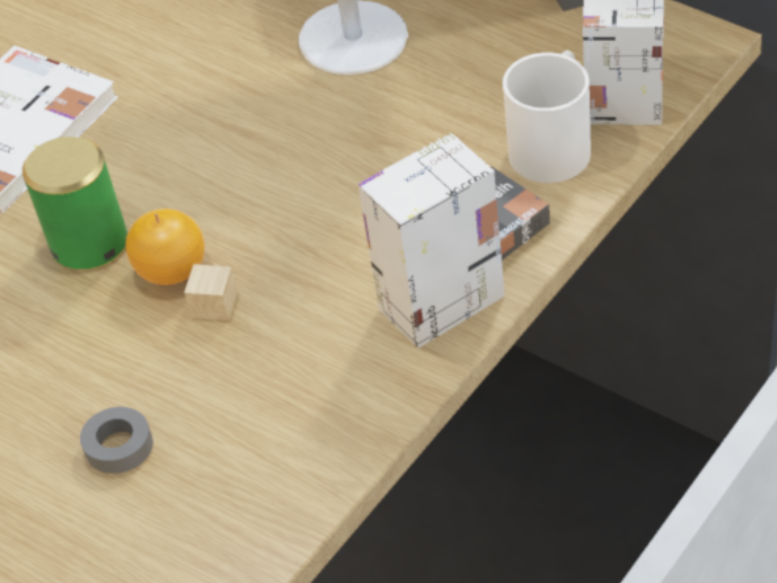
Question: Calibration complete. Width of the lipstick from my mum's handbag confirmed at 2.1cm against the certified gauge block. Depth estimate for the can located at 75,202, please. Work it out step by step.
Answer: True size ~ 7.2 cm
Endpoints: (37, 215), (113, 190)
Size in the image = sqrt((113 - 37)**2 + (215 - 190)**2) = 80 px
Focal length ~ 1800 px
Depth = focal length * true size / size in the image = 1800 * 7.2 / 80 = 162.0 cm
